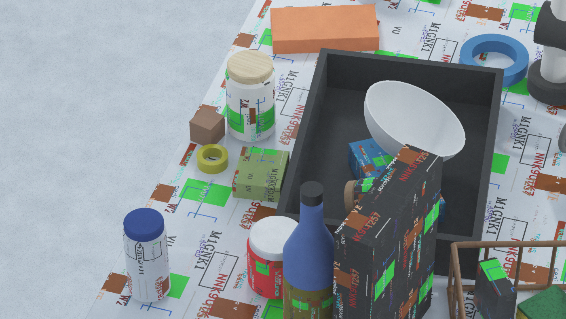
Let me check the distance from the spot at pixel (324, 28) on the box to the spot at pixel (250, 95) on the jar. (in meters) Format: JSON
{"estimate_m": 0.29}
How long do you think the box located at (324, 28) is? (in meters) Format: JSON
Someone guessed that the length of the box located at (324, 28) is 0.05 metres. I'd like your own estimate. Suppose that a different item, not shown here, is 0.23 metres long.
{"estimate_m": 0.18}
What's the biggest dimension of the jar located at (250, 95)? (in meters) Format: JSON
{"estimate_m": 0.15}
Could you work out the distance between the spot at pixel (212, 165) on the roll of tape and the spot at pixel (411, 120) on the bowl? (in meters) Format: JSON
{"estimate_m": 0.32}
